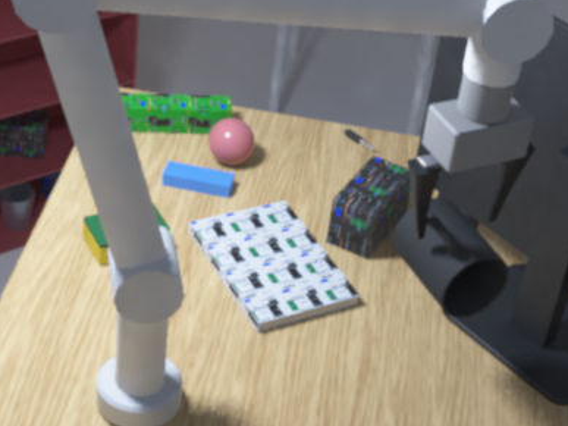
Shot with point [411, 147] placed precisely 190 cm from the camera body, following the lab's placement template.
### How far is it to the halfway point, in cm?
95 cm

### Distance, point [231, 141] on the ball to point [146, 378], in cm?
48 cm

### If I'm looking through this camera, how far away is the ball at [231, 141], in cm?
177.4 cm

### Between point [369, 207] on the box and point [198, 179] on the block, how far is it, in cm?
24.8 cm

